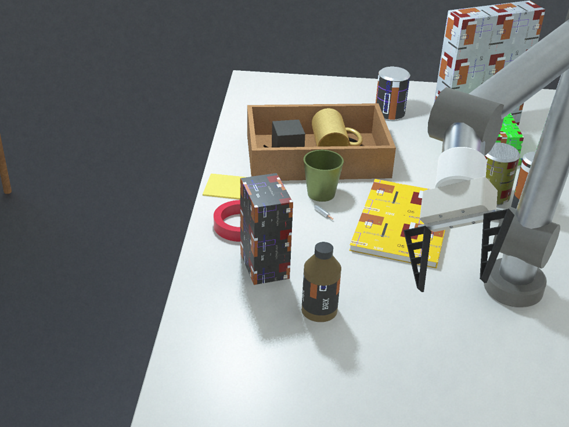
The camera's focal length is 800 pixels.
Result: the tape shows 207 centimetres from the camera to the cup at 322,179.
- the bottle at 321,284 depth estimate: 168 centimetres
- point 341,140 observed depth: 233 centimetres
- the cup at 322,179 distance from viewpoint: 207 centimetres
